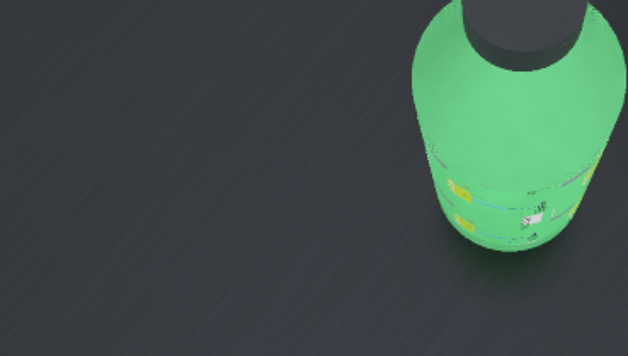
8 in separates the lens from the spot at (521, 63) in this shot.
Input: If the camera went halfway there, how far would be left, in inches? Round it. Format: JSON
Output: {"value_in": 4}
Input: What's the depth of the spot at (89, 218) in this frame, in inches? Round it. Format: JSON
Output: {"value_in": 16}
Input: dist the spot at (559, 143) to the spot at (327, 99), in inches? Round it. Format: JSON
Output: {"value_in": 7}
